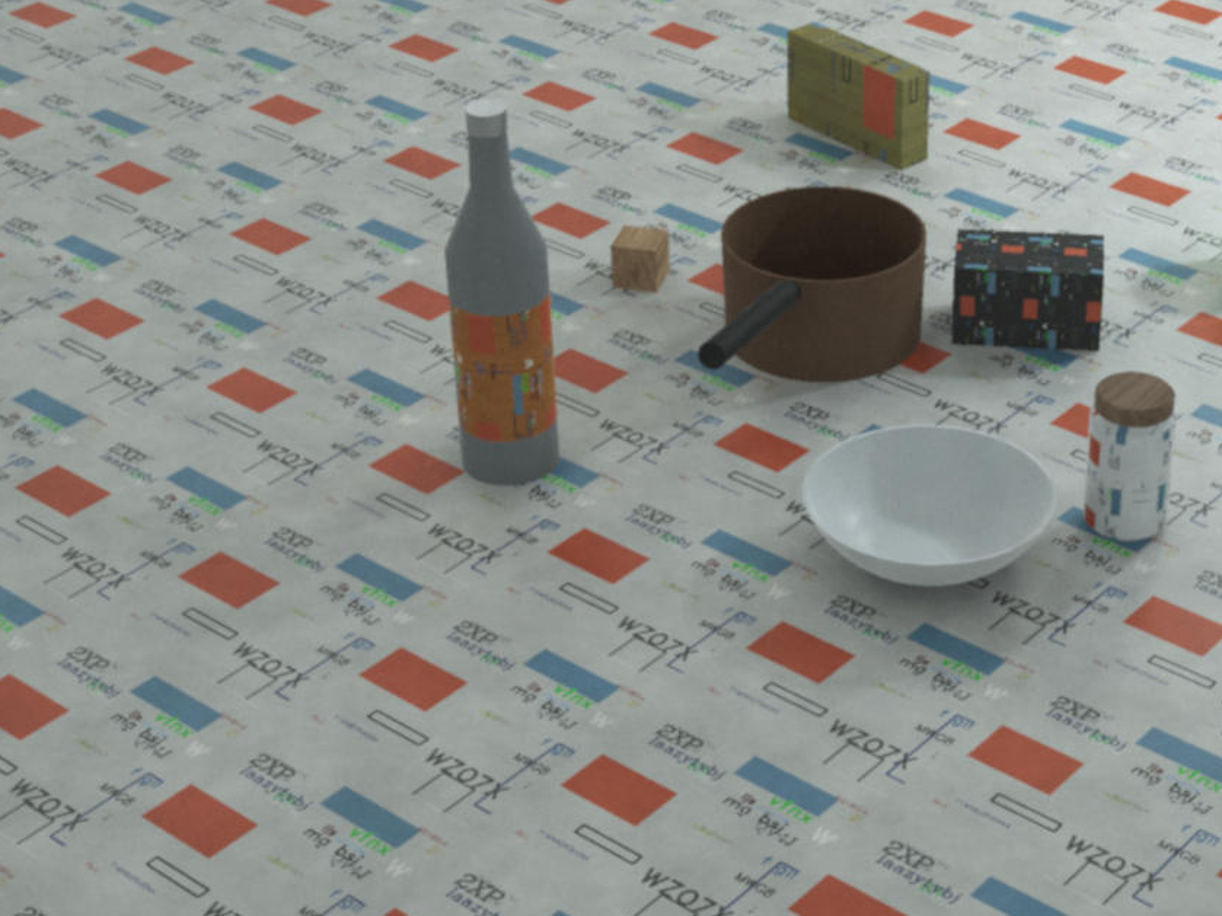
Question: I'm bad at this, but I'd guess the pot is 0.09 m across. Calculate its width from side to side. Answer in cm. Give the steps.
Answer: Distance ≈ 215.1 cm
Endpoints: (723, 271), (922, 297)
Span in pixels = √((922 − 723)² + (297 − 271)²) = 201 px
Focal length ≈ 2630 px
Physical span = distance × span in pixels / focal length = 215.1 × 201 / 2630 = 16.4 cm
